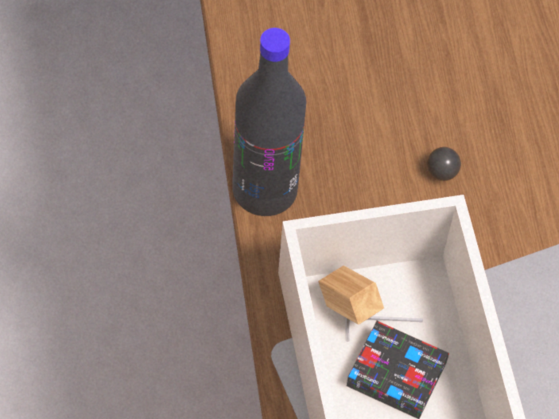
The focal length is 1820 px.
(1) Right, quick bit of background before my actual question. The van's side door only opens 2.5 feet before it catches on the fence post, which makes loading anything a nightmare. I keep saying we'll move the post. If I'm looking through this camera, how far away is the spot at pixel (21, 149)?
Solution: 9.5 feet.
